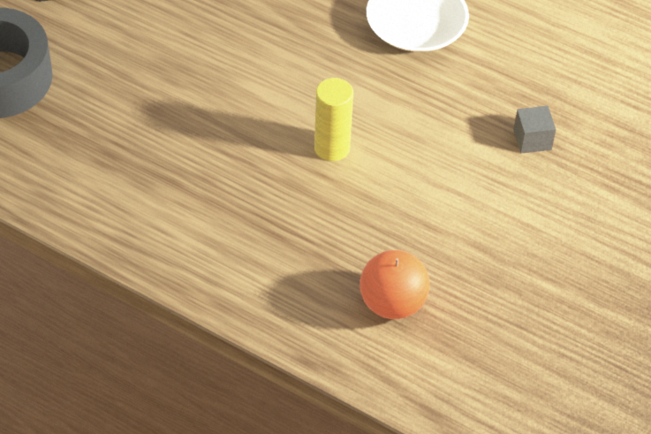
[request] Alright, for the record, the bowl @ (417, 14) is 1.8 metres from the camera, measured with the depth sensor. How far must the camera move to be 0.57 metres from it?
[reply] 1.23 metres
